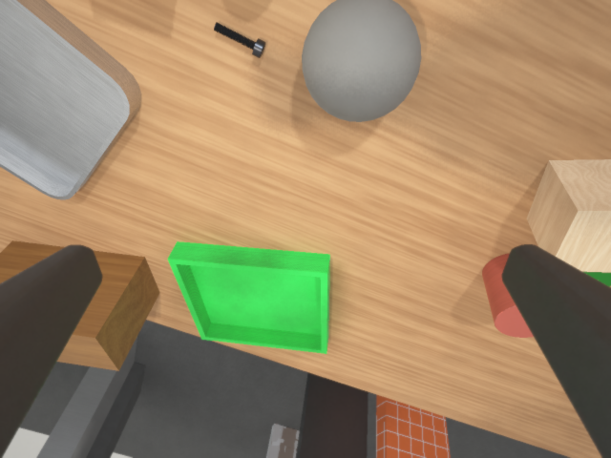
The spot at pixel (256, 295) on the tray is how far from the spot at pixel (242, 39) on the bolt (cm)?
24.8
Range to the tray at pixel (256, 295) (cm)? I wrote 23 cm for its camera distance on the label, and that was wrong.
38.6
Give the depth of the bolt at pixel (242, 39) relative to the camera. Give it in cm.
21.1
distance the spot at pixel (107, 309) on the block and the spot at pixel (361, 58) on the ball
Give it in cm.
29.7
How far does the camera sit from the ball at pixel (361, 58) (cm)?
16.1
